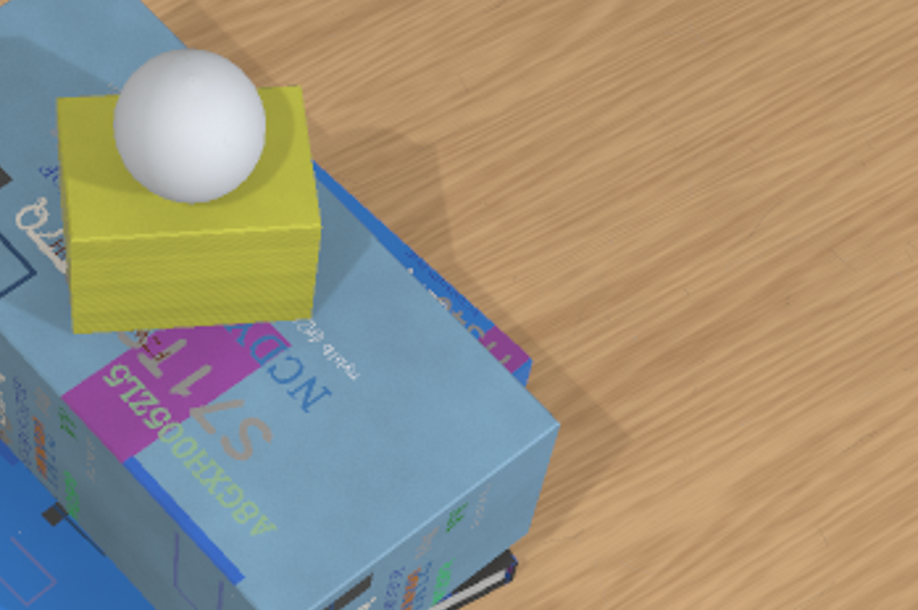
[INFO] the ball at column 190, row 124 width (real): 1.6 in
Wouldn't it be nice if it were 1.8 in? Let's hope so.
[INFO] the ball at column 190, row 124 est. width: 1.6 in
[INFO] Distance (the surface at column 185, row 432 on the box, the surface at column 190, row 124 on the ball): 4 in
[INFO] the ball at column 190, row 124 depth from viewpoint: 28.1 in
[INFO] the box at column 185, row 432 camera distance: 30.6 in
